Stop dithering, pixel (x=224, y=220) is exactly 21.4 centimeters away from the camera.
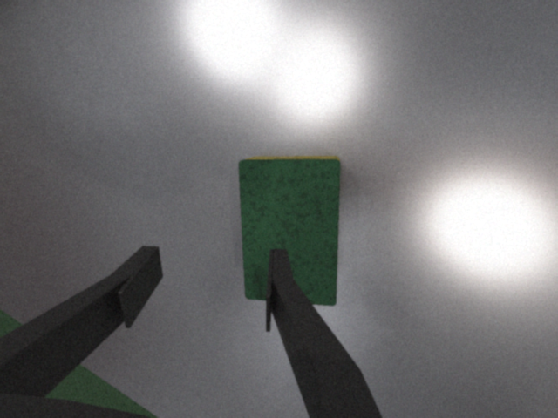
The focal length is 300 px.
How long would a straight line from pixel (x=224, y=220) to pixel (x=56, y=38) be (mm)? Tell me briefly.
Straight line: 167 mm.
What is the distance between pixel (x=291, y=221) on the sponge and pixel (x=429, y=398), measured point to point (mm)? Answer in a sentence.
I get 171 mm.
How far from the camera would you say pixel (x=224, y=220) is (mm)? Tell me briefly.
Depth: 214 mm.
